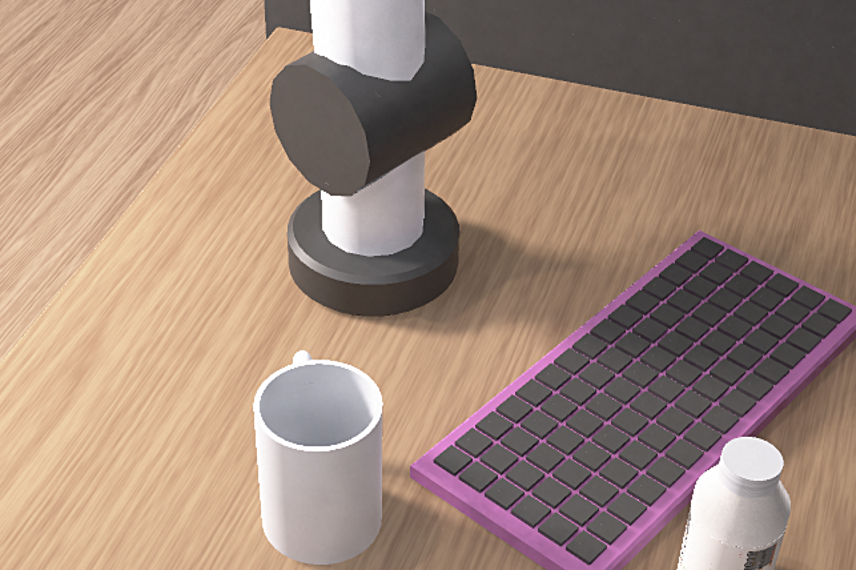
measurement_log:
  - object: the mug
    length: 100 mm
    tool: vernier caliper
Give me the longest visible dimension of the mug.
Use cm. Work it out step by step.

Real size = 10.0 cm (your figure)
No estimate is needed, so the answer is 10.0 cm.
